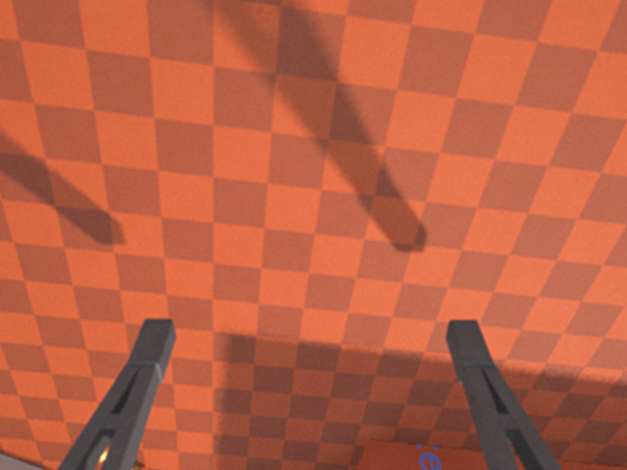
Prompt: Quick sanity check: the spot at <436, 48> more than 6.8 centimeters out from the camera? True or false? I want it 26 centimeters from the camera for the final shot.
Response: true

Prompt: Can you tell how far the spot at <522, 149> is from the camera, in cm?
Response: 11.2 centimeters

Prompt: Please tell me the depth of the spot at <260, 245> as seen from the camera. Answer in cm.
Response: 12.8 centimeters

